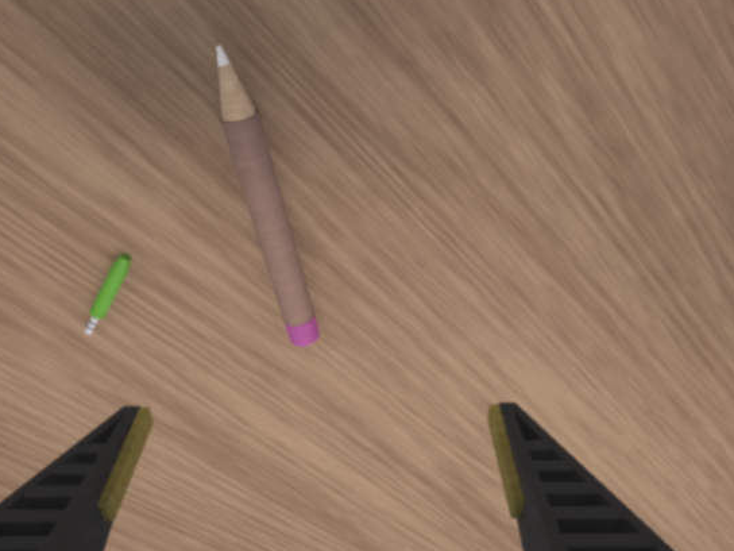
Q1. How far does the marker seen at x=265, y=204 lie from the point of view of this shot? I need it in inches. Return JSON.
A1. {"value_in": 9}

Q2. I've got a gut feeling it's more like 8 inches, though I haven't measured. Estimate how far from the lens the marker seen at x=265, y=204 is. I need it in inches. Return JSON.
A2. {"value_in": 9}

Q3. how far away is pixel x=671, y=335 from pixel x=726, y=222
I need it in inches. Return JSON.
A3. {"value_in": 3}

